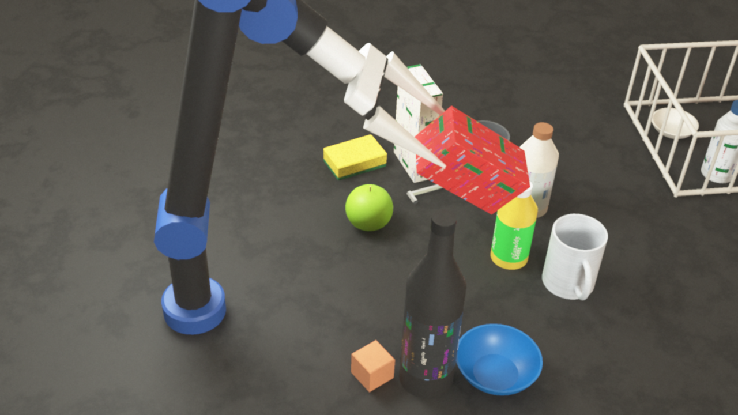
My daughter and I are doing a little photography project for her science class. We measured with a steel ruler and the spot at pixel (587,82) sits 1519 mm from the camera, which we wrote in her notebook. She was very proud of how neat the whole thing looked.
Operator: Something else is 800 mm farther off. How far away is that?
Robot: 2319 mm
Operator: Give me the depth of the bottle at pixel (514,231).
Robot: about 1158 mm
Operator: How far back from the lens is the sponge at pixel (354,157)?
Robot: about 1321 mm
